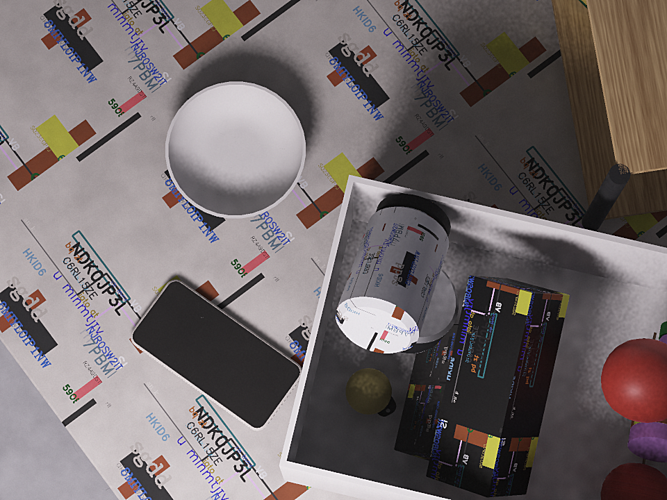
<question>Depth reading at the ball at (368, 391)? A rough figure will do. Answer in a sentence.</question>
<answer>The range from the camera to the ball at (368, 391) is 6 ft.</answer>
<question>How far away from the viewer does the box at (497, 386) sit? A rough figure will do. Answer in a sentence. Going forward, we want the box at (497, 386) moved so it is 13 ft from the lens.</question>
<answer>Seen from the camera, the box at (497, 386) lies at a depth of 6 ft.</answer>
